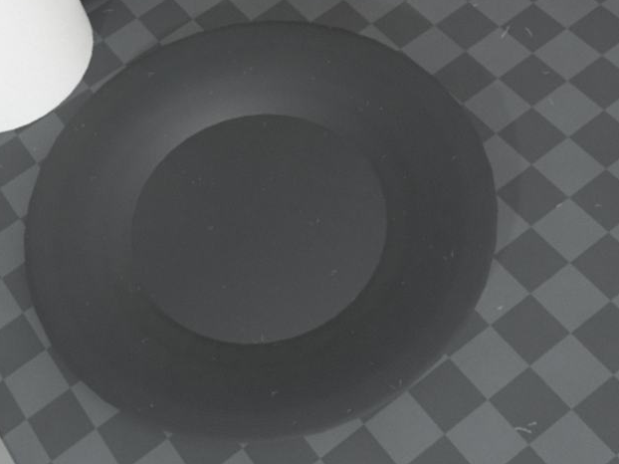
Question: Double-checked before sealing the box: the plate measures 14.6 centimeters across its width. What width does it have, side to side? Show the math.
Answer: Actual size = 14.6 cm (from the question)
No estimate is needed, so the answer is 14.6 cm.
